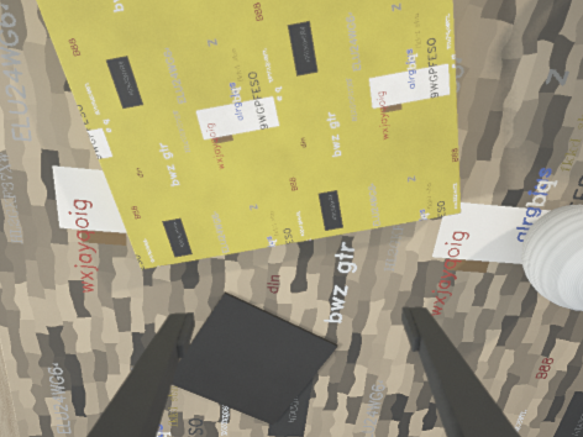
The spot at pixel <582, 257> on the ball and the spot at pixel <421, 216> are 8.5cm apart.
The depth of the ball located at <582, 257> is 24.1cm.
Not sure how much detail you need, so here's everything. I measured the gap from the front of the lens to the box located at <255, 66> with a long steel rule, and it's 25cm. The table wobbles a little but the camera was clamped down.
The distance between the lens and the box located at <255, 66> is 25cm.
